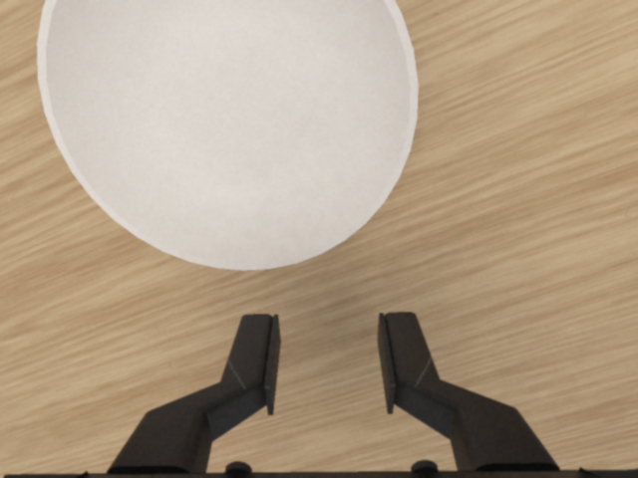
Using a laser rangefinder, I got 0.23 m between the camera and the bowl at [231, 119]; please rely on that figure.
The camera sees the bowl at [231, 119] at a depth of 0.23 m.
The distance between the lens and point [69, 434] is 0.361 m.
